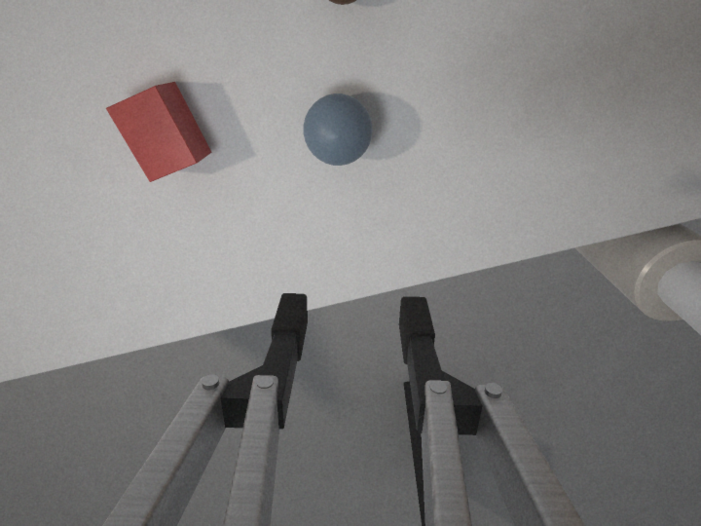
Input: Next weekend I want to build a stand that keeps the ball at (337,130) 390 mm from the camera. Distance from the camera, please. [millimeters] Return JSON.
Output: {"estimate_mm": 339}
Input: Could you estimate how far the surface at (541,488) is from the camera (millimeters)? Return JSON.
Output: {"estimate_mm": 96}
